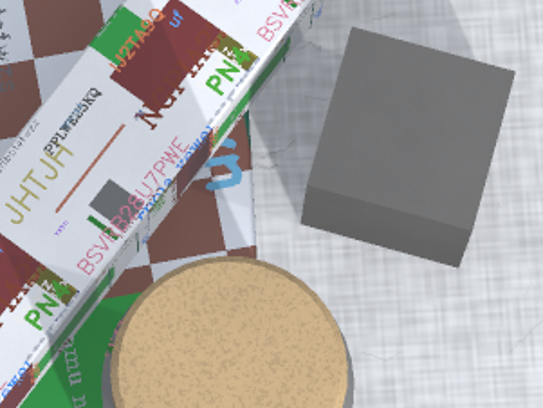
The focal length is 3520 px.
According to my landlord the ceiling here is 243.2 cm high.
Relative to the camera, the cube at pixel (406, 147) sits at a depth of 100.4 cm.
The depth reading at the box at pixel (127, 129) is 101.5 cm.
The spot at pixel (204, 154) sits 103.6 cm from the camera.
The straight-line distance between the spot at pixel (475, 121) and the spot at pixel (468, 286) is 6.1 cm.
